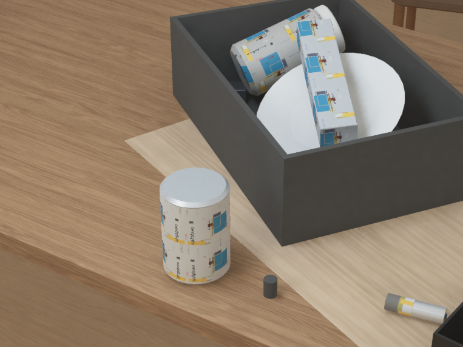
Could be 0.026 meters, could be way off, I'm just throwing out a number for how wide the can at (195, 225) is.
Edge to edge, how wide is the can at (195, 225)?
approximately 0.072 meters

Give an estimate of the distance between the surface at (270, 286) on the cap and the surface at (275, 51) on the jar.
approximately 0.4 meters

